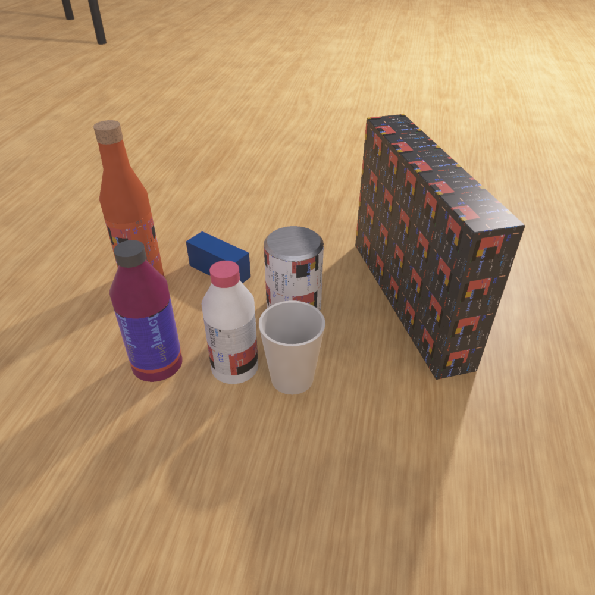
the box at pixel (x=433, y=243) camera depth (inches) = 22.5
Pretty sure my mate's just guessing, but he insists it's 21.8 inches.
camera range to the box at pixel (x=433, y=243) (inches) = 22.5
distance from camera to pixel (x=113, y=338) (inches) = 26.5
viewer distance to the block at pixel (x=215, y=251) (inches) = 29.3
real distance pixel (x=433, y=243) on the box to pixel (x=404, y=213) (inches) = 3
